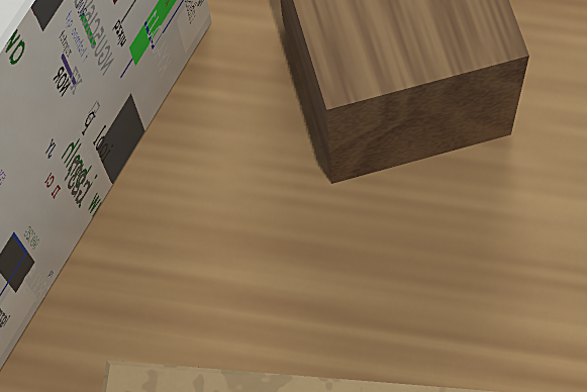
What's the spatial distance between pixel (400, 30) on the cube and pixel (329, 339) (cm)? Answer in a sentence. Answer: They're about 5.5 cm apart.
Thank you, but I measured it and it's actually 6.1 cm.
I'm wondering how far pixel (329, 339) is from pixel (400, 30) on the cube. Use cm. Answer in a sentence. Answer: It comes to 6.1 cm.
